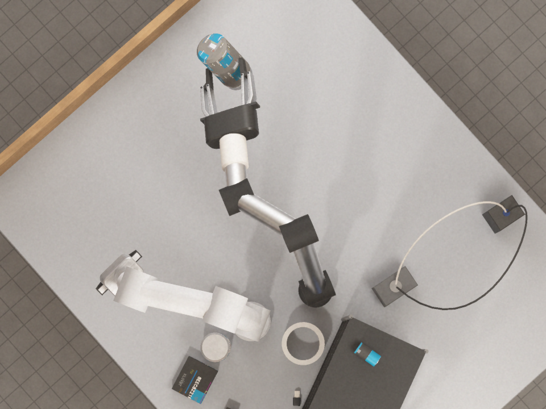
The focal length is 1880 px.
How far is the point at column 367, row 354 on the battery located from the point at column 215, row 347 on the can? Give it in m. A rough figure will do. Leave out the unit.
0.5
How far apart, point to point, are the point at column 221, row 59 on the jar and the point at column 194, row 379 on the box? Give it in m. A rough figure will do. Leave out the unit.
0.8
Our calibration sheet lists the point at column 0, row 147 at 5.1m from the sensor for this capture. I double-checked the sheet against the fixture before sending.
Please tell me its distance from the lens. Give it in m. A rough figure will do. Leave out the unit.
5.1
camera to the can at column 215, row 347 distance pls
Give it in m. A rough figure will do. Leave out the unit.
4.2
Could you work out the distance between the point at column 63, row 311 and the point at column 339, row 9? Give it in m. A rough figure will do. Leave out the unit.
1.2
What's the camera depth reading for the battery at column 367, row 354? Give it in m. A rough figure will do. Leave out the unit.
3.8
